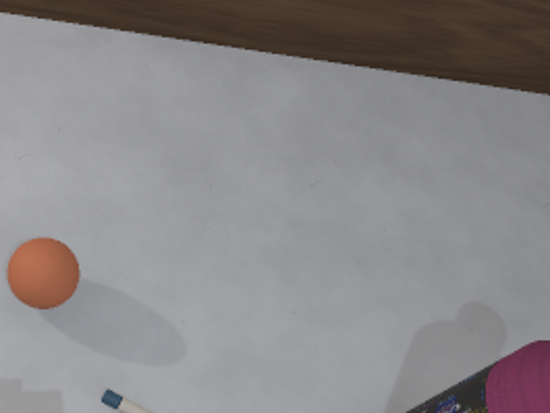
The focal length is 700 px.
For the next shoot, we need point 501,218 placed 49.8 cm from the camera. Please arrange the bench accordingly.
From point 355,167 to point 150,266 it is 21.1 cm.
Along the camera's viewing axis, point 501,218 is 62.3 cm out.
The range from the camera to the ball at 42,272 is 37.3 cm.
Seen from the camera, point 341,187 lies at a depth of 56.8 cm.
